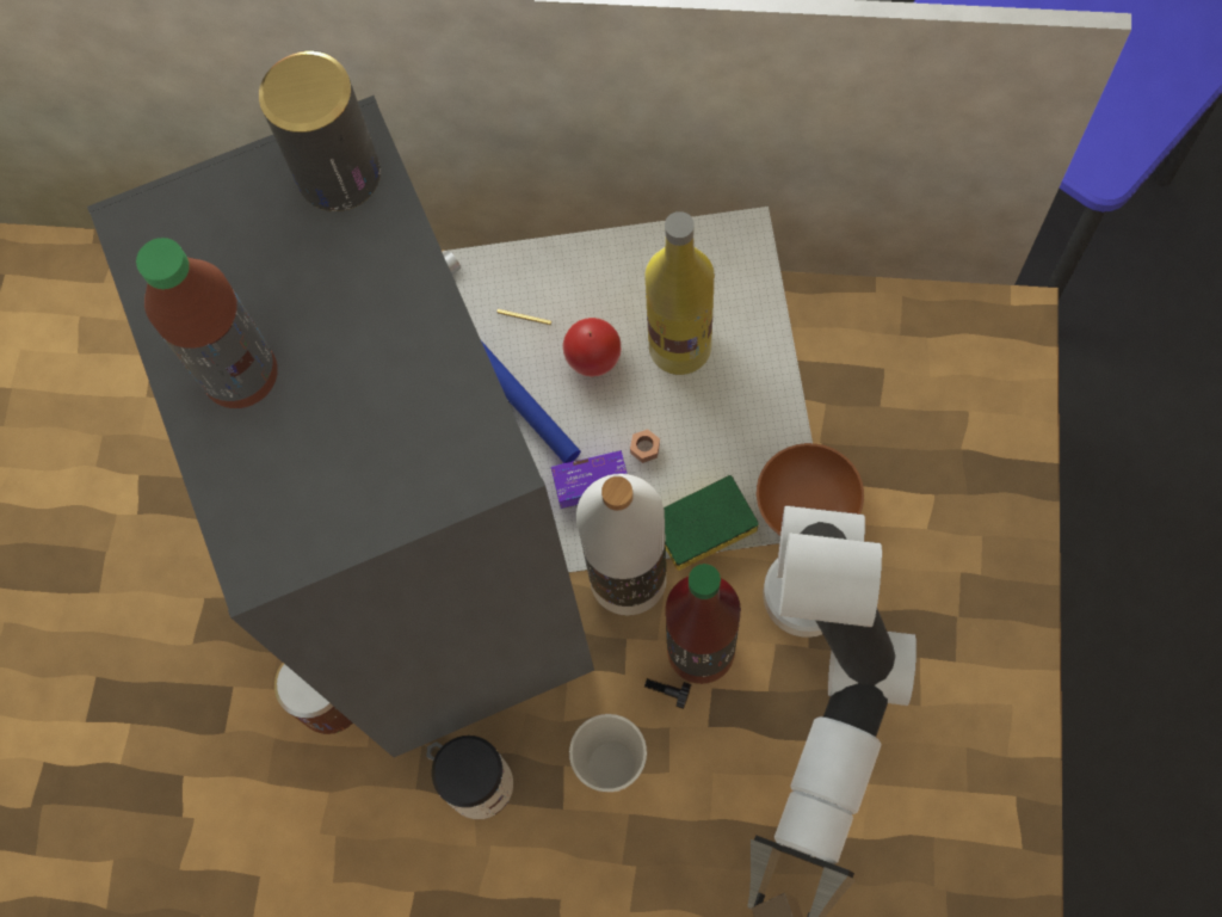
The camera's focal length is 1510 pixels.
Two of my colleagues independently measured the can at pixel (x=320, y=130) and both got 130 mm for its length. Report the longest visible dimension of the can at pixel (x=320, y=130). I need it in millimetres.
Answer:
The answer is 130 mm.
